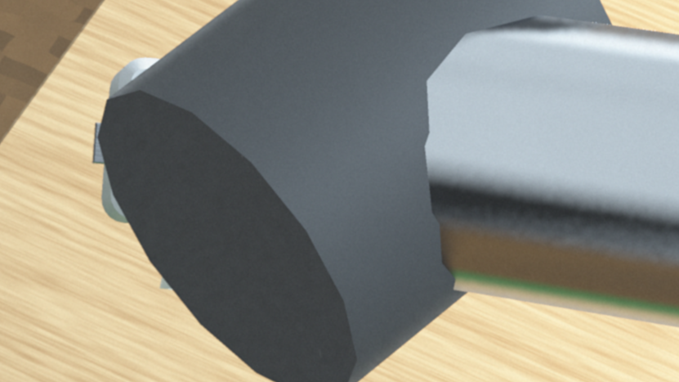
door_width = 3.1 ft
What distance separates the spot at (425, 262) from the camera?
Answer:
4.1 ft.
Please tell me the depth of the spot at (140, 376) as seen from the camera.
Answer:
I'd estimate 6.4 ft.
